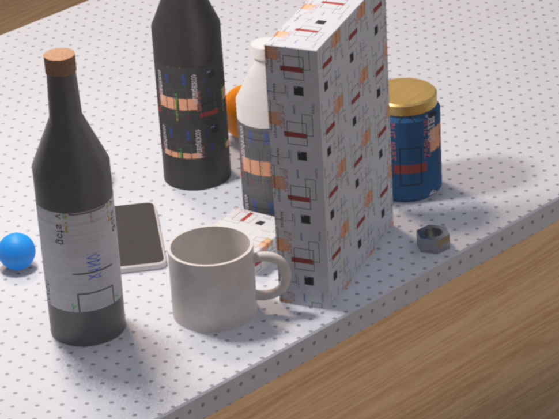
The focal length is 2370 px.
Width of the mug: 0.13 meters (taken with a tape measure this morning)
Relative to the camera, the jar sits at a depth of 2.75 meters.
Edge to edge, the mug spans 0.13 meters.
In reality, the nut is 0.04 meters wide.
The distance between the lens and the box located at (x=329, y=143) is 2.51 meters.
